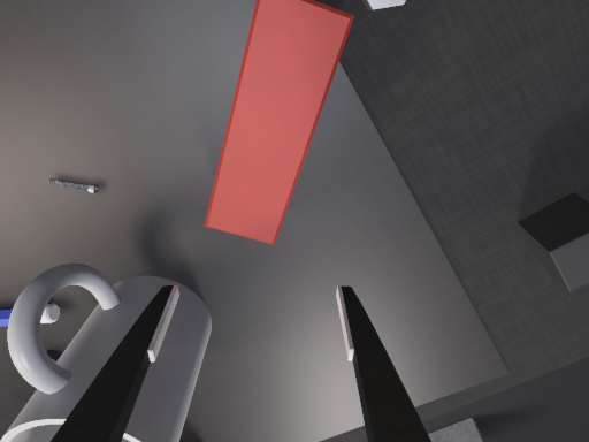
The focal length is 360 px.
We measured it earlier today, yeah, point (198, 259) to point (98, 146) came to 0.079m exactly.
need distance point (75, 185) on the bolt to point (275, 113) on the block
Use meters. around 0.118m
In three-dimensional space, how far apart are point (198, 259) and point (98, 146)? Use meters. 0.079m
